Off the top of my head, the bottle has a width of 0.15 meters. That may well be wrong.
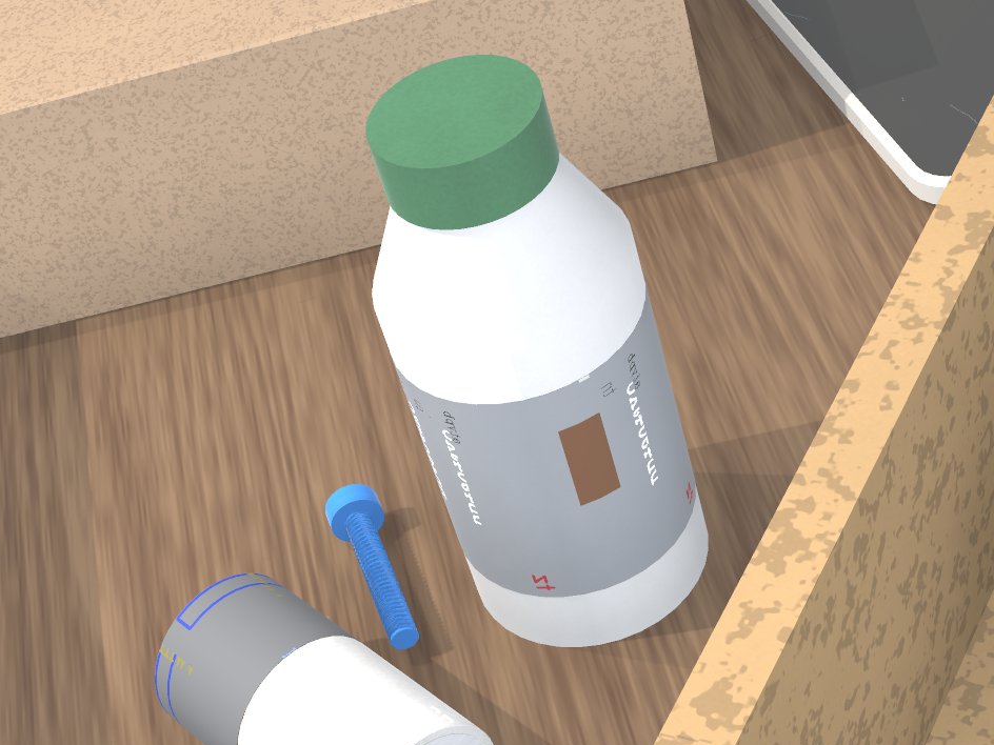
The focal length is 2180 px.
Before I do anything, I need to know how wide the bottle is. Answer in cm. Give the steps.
Depth ≈ 38.4 cm
Endpoints: (405, 394), (650, 307)
Size in the image = sqrt((650 - 405)^2 + (394 - 307)^2) = 260 px
Physical size = depth * size in the image / focal length = 38.4 * 260 / 2180 = 4.6 cm
